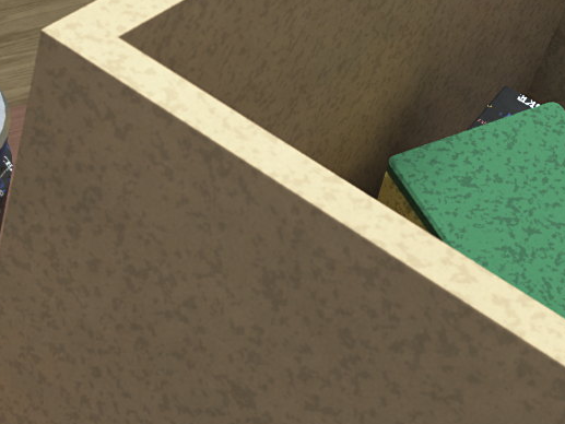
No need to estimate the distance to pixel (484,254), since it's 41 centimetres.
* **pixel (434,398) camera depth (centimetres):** 28
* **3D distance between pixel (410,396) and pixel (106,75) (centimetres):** 8
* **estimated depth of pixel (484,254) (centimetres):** 41
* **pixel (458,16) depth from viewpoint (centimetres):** 49
